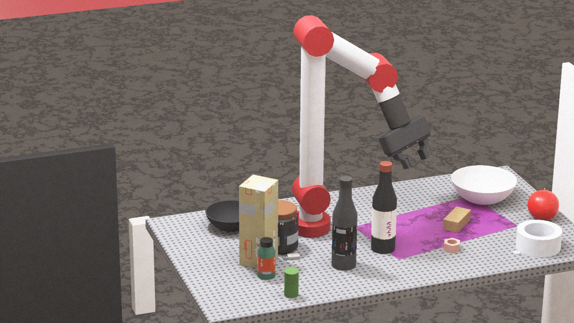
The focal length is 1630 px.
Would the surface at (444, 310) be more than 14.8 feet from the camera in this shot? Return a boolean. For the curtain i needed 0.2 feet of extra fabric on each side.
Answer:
true
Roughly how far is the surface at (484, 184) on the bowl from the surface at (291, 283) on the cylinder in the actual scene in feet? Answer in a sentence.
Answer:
Measured in 3D, the distance from the surface at (484, 184) on the bowl to the surface at (291, 283) on the cylinder is 2.6 feet.
